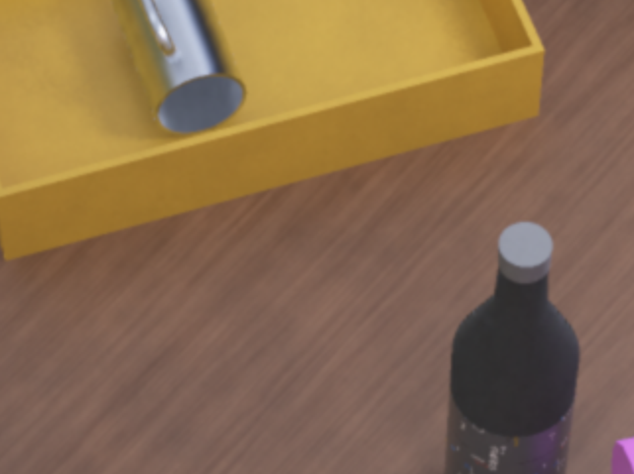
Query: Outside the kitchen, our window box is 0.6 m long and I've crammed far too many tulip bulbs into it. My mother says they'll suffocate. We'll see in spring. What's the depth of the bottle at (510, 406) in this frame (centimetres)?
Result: It's 191 cm away.
